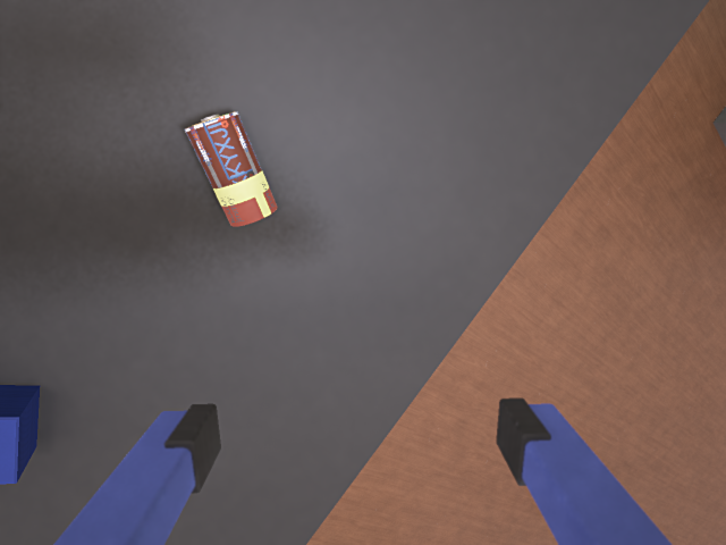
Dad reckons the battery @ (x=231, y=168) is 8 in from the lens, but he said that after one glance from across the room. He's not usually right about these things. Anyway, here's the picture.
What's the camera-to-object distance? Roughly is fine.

About 7 in.

